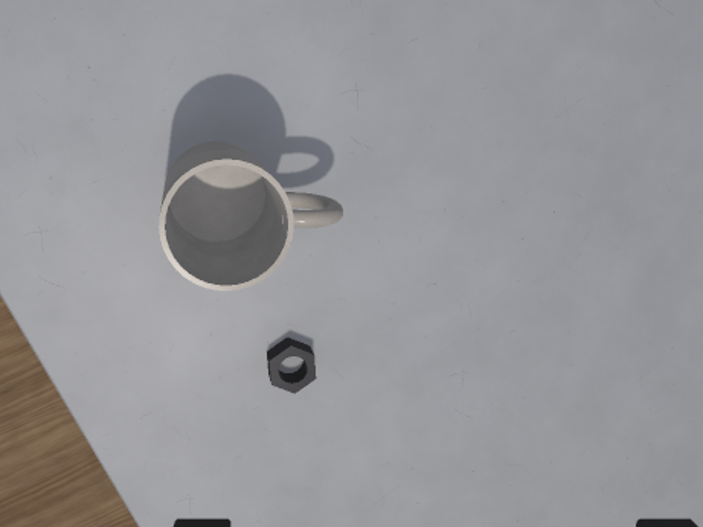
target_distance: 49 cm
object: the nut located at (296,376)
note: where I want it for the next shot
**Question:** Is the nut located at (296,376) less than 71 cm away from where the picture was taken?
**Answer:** Yep.

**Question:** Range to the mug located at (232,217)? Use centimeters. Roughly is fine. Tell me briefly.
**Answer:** The z-distance from the camera to the mug located at (232,217) is 44 cm.

